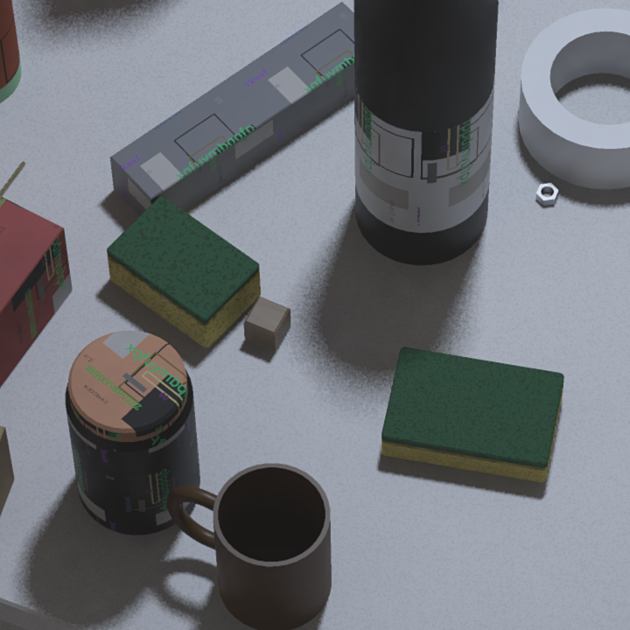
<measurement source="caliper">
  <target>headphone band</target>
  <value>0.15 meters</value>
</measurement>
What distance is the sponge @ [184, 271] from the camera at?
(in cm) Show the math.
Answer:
Real span: about 6.5 cm
Edges: (154, 312), (213, 231)
Span in pixels = sqrt((213 - 154)^2 + (312 - 231)^2) = 100 px
Focal length: about 3550 px
Distance from the camera = focal length * real span / span in pixels = 3550 * 6.5 / 100 = 230.8 cm
